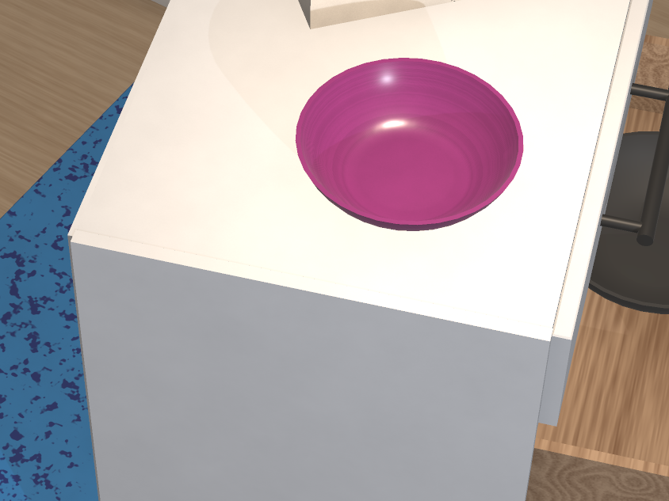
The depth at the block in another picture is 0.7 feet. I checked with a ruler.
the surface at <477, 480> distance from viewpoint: 4.5 feet
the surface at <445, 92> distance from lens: 4.4 feet
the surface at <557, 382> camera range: 4.3 feet
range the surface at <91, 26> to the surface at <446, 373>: 6.8 feet
